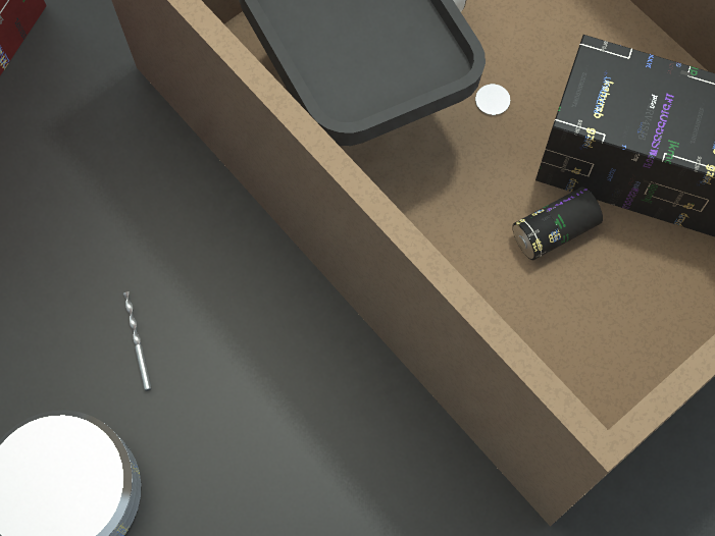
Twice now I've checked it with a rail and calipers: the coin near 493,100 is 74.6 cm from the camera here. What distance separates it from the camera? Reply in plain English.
No need to estimate: it's 74.6 cm.
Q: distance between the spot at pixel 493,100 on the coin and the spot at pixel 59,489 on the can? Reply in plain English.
Straight line: 36.4 cm.
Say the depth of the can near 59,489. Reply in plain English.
The camera is 62.9 cm from the can near 59,489.
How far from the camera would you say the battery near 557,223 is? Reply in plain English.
Depth: 68.9 cm.
